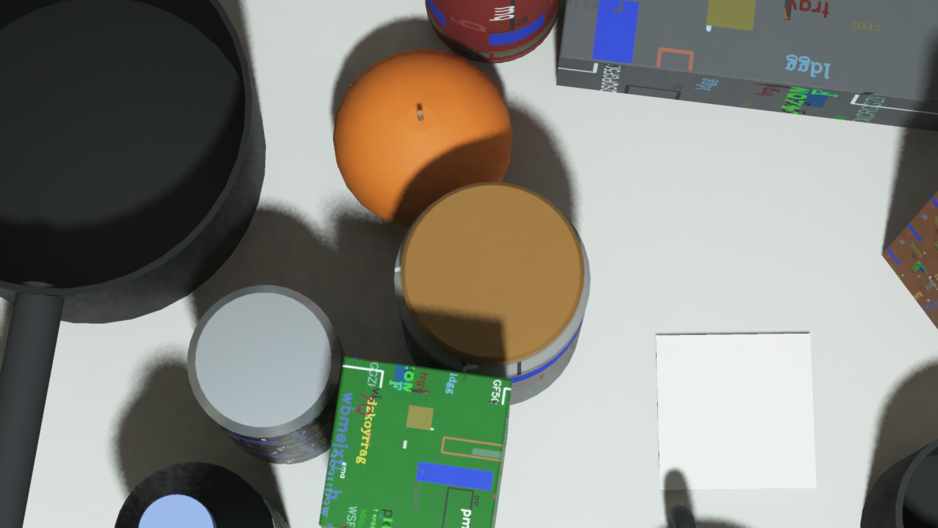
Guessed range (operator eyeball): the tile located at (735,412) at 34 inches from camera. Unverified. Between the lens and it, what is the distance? Approximately 43.8 inches.
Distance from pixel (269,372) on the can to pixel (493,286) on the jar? Approximately 4 inches.
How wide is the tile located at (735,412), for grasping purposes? Approximately 2.9 inches.
